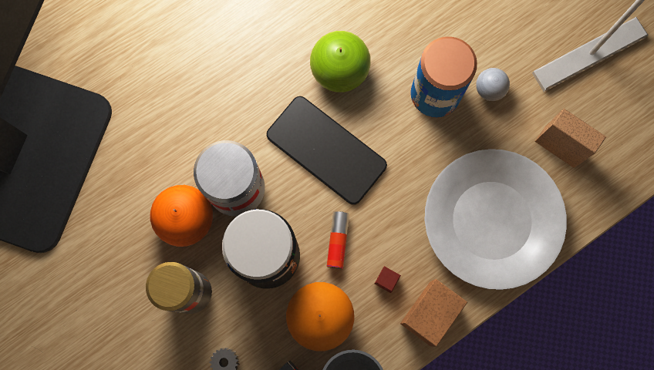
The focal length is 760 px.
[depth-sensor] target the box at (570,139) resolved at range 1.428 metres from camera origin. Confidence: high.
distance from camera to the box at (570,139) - 1.428 metres
